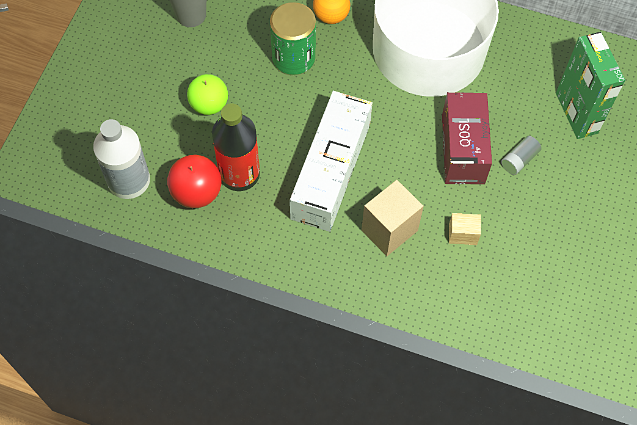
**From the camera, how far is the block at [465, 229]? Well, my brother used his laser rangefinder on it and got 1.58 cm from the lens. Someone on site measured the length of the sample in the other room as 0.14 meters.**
1.58 cm can't be right. It looks like about 1.58 meters.

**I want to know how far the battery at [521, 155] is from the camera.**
Roughly 1.64 meters.

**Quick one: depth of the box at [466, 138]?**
Roughly 1.61 meters.

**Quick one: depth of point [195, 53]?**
Roughly 1.76 meters.

